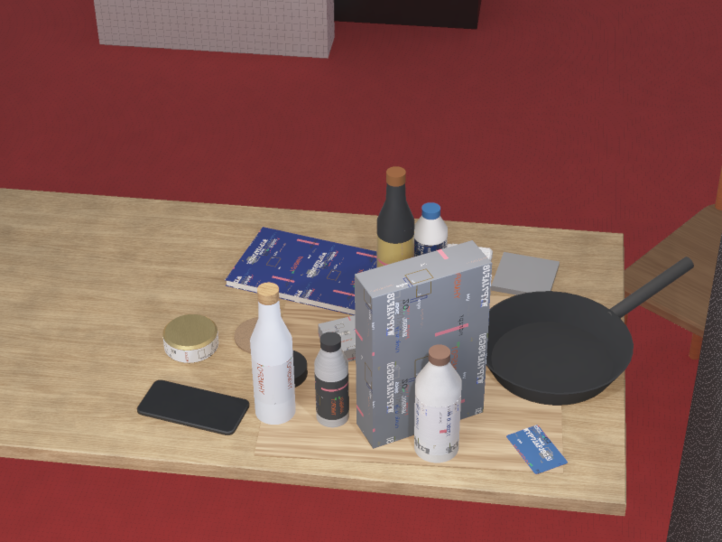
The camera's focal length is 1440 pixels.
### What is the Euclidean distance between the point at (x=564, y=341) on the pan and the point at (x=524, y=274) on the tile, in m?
0.17

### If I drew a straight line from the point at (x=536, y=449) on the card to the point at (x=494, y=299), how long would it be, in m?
0.34

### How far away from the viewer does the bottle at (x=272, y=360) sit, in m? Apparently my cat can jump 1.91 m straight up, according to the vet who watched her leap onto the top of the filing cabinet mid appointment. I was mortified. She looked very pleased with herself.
2.05

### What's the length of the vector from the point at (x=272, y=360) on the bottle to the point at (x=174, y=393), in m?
0.21

